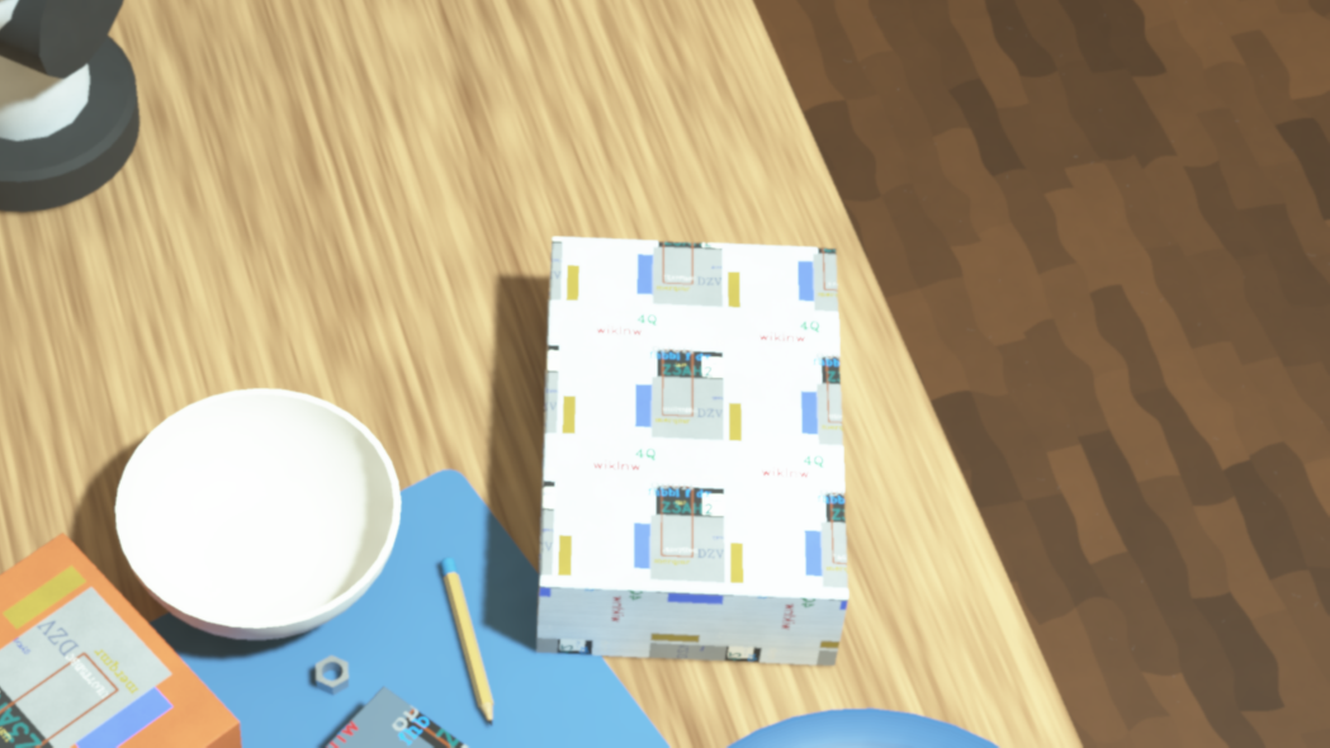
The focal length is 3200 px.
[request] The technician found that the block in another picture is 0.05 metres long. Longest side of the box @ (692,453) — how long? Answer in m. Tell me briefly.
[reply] I'd say 0.23 metres.
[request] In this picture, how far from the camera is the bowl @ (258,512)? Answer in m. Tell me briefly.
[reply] Maybe 1.66 metres.
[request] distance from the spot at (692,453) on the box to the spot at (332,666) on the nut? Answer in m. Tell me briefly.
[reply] 0.21 metres or so.
